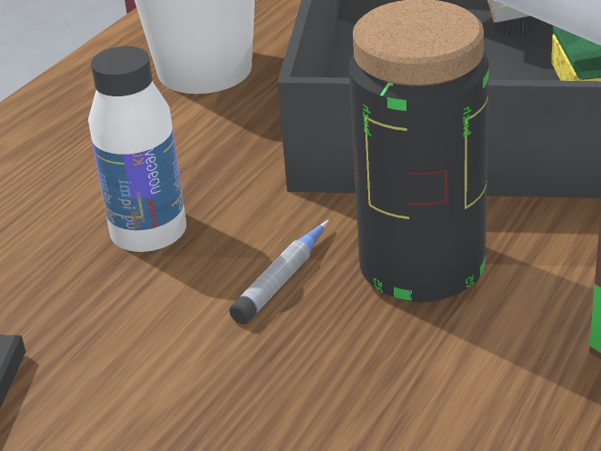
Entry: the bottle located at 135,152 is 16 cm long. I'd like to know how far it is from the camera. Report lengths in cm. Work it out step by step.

Actual size: about 16.0 cm (given)
Endpoints: (118, 46), (150, 250)
Apparent size = sqrt((150 - 118)^2 + (250 - 46)^2) = 206 px
Focal length: about 1230 px
Distance from the camera = focal length * actual size / apparent size = 1230 * 16.0 / 206 = 95.5 cm
